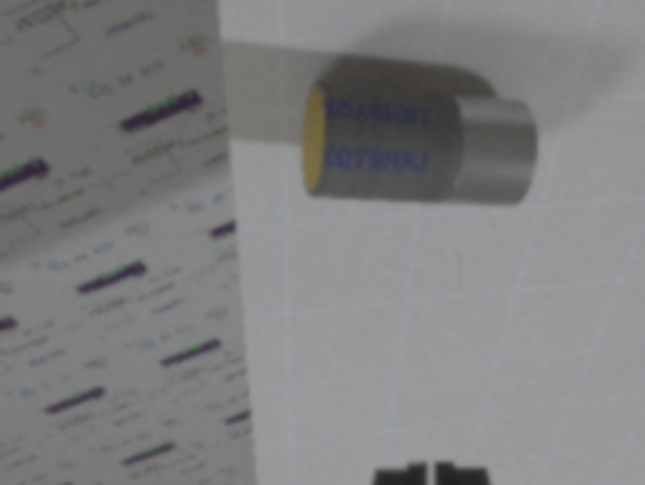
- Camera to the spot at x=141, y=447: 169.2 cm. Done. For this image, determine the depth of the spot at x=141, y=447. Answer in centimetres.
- 169.2 cm.
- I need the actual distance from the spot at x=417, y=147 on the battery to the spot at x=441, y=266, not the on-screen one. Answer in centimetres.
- 8.5 cm.
